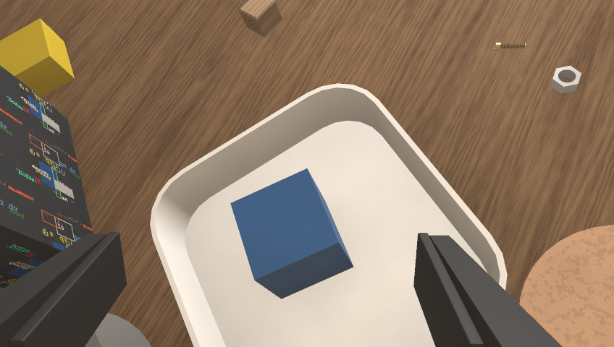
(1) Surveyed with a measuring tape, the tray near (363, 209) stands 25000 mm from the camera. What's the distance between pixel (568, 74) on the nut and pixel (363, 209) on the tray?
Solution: approximately 138 mm
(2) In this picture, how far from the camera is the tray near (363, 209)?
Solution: About 259 mm, going by the photo. Is 25000 mm a typo?
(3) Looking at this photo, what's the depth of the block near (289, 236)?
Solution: approximately 218 mm
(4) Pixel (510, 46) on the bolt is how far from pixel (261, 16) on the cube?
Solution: approximately 162 mm
